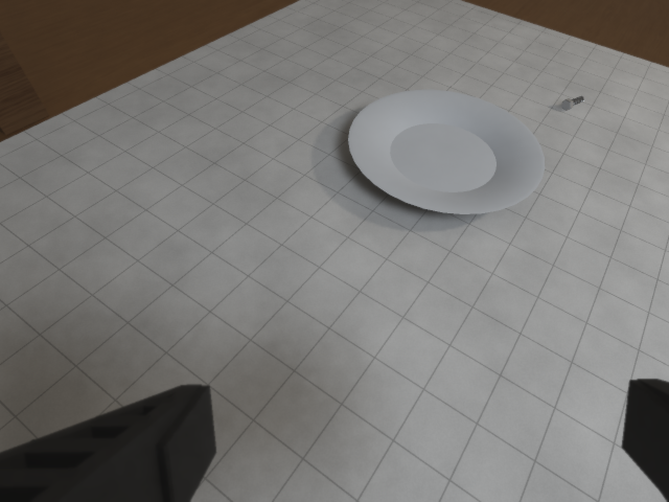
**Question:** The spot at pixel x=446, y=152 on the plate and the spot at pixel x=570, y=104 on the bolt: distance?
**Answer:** The direct distance between the spot at pixel x=446, y=152 on the plate and the spot at pixel x=570, y=104 on the bolt works out to 14.4cm.

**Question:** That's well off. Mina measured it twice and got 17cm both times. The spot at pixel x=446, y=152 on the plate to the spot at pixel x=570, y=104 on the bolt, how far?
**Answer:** The segment joining the spot at pixel x=446, y=152 on the plate and the spot at pixel x=570, y=104 on the bolt has a length of 17cm.

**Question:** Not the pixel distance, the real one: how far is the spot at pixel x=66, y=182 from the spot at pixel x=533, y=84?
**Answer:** Measured in 3D, the distance from the spot at pixel x=66, y=182 to the spot at pixel x=533, y=84 is 48.7cm.

